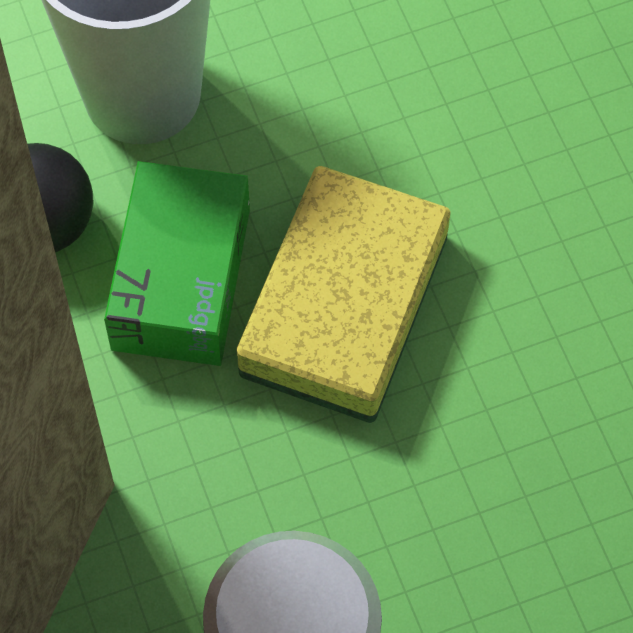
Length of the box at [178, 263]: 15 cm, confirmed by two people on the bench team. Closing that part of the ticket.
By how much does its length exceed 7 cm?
8 cm.
